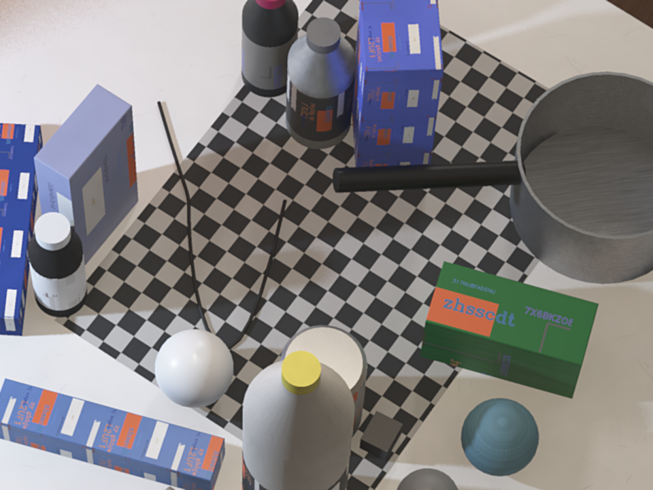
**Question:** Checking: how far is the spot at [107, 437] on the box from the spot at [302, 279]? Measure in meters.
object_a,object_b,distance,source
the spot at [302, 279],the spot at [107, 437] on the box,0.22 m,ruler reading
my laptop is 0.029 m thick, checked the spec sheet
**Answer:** 0.22 m

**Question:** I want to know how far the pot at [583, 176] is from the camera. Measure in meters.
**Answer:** 2.21 m

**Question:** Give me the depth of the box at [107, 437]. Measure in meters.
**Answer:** 2.06 m

